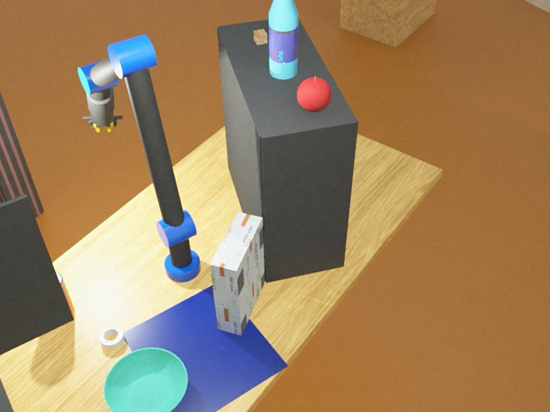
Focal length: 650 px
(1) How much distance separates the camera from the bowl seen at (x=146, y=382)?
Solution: 1.39 m
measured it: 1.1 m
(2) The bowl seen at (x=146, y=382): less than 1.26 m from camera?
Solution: Yep
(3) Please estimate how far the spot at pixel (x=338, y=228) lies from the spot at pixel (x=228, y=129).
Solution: 0.33 m
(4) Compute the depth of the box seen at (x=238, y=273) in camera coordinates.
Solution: 1.06 m
